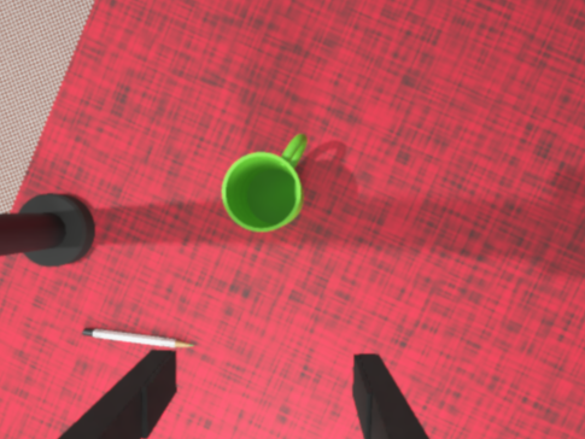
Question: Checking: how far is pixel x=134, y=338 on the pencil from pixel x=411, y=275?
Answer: 34.9 cm

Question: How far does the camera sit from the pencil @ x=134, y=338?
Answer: 41.7 cm

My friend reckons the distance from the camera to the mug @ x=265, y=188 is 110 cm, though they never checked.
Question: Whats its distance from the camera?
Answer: 40.7 cm

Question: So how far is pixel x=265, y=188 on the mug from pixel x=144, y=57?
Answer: 22 cm

